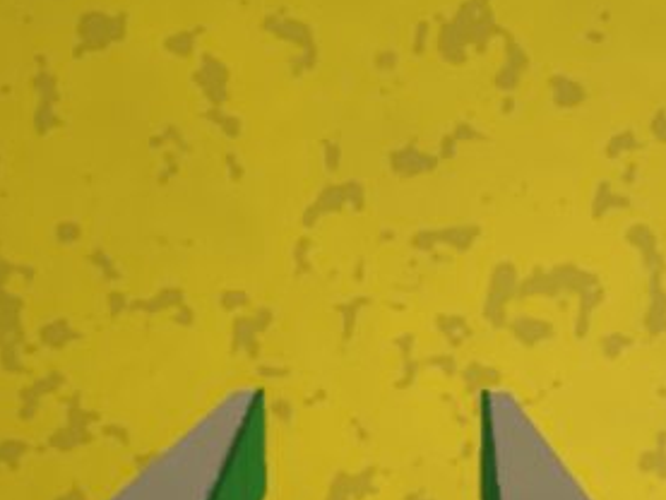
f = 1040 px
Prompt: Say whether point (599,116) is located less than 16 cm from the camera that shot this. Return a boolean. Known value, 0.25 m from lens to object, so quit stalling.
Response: false

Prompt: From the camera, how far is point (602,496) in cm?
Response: about 27.7 cm

